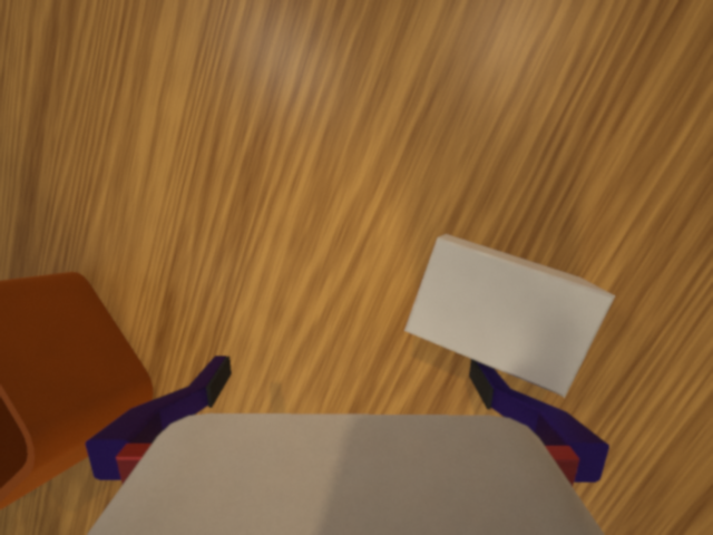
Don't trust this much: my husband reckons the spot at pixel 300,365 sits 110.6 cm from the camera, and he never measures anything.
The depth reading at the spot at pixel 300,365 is 21.7 cm.
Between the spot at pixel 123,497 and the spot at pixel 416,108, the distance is 18.4 cm.
